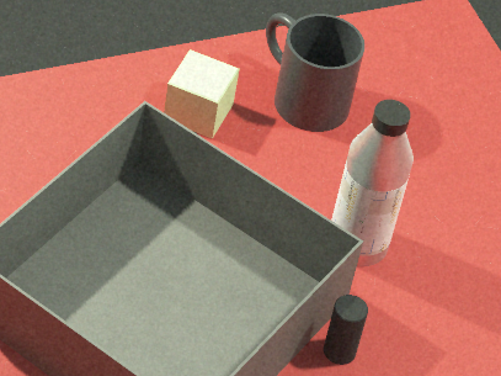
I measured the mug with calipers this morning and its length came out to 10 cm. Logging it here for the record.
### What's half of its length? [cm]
5 cm

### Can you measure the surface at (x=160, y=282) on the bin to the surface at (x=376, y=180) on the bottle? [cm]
roughly 19 cm

